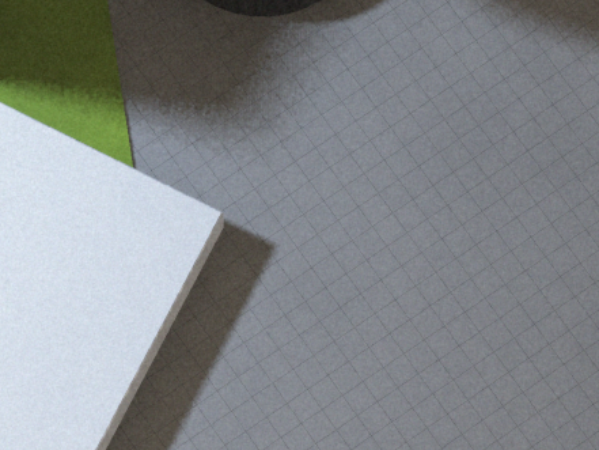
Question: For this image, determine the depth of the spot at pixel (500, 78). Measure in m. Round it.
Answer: 2

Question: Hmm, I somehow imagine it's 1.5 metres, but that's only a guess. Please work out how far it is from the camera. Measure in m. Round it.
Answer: 2

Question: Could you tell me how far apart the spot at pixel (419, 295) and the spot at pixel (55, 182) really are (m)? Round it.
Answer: 0.2

